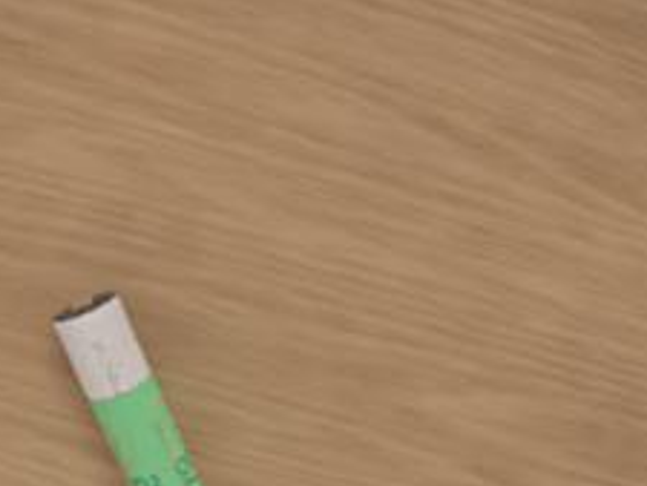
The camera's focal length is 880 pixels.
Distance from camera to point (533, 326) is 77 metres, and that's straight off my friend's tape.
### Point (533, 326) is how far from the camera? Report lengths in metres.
I think there's been a mix-up: it looks like 0.25 metres, not 77 metres.

